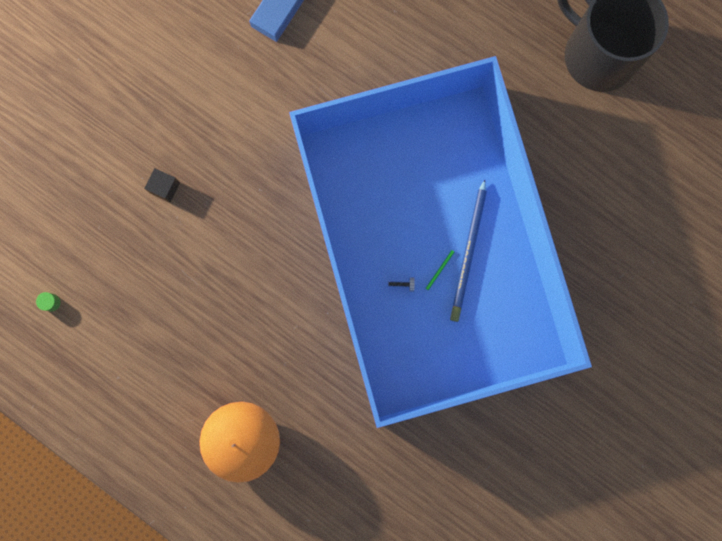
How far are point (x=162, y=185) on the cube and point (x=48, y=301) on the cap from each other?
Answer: 15.8 cm
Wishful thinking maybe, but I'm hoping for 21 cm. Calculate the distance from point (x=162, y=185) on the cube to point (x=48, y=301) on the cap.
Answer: 15.8 cm
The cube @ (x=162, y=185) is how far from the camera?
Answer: 83.7 cm
